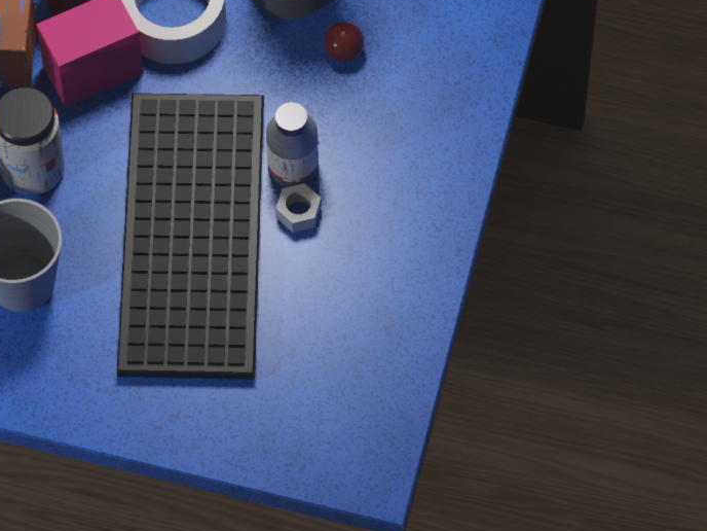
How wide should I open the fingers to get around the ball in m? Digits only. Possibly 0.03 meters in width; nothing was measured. 0.04
